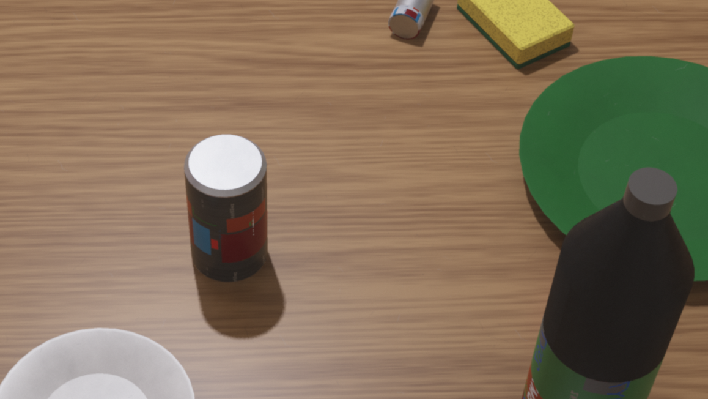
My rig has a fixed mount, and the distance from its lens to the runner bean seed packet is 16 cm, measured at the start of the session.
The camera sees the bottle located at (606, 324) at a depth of 88 cm.
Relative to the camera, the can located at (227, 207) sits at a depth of 107.7 cm.
